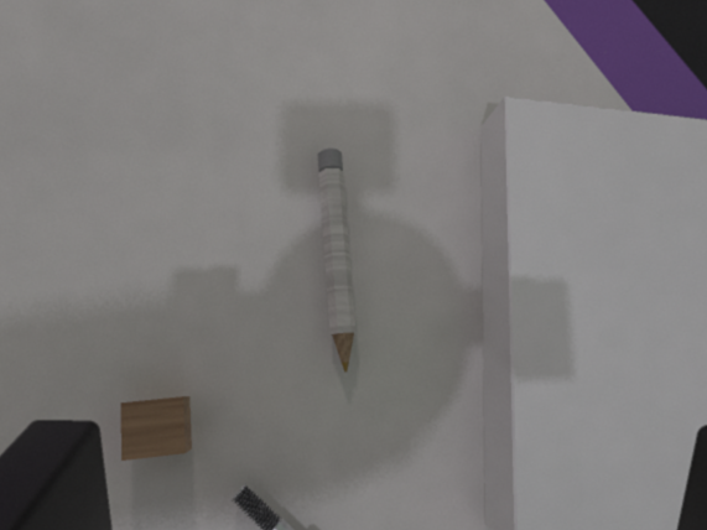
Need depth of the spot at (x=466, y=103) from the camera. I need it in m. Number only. 0.262
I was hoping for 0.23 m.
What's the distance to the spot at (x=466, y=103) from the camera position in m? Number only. 0.262
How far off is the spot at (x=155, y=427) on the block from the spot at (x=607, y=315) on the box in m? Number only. 0.17
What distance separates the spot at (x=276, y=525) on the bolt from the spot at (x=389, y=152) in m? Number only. 0.155
